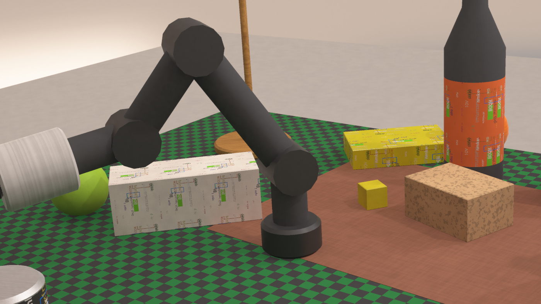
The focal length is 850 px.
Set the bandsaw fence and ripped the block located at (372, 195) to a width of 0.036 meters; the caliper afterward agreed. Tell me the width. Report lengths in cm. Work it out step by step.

Physical span ~ 3.6 cm (from the question)
No estimate is needed, so the answer is 3.6 cm.
